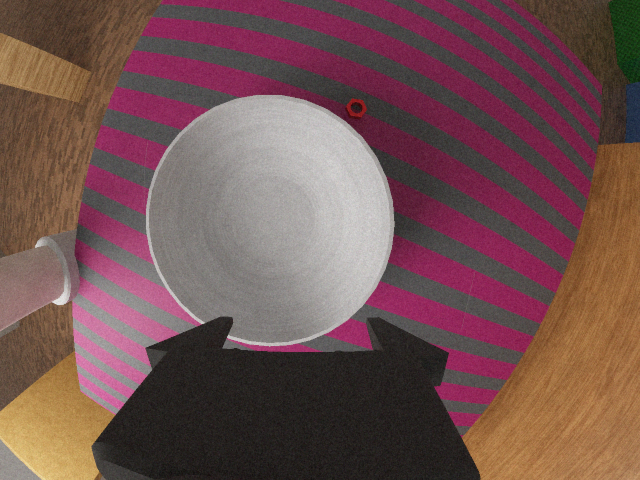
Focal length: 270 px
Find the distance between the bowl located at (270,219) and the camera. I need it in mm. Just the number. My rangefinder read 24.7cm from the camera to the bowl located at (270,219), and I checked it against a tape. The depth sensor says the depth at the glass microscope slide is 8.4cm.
247
